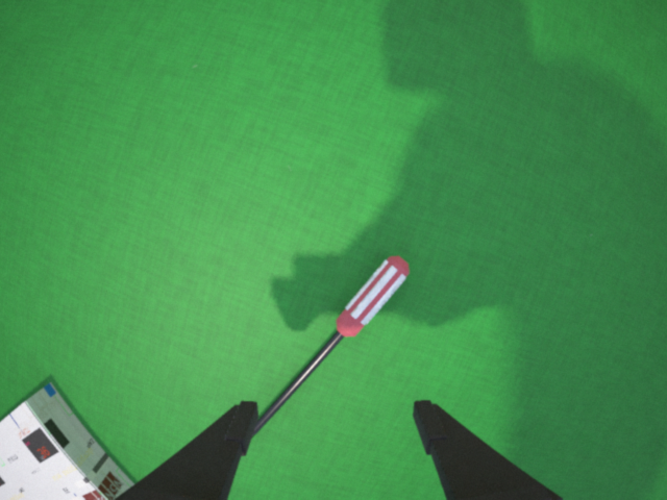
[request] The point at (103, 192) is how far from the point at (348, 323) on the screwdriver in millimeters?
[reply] Somewhere around 134mm.
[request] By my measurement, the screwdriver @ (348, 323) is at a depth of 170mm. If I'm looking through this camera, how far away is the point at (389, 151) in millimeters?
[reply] The depth is 172mm.
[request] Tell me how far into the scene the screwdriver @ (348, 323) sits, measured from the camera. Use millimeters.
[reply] It's 170mm away.
